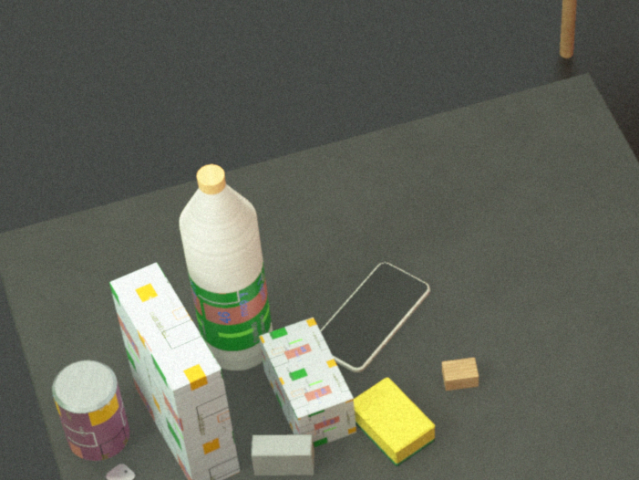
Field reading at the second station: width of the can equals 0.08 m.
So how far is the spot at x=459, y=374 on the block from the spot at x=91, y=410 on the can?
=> About 0.49 m.
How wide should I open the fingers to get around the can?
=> 0.08 m.
